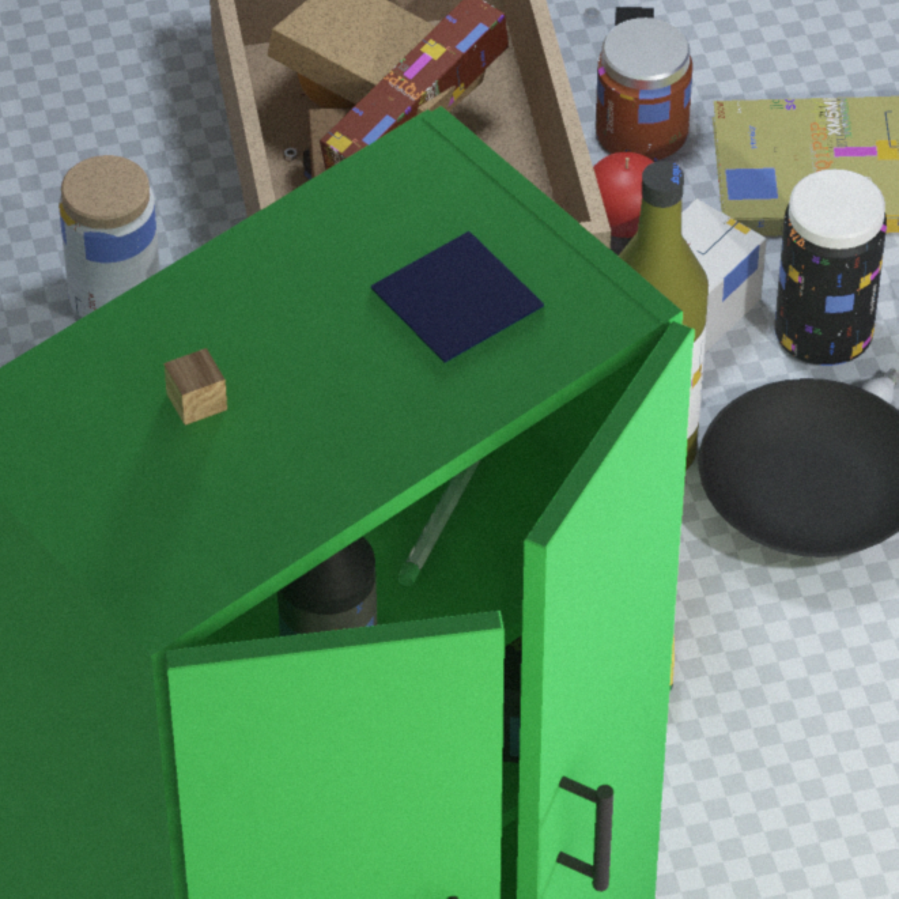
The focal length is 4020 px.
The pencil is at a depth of 8.2 feet.
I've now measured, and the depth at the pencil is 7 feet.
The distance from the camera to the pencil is 7 feet.
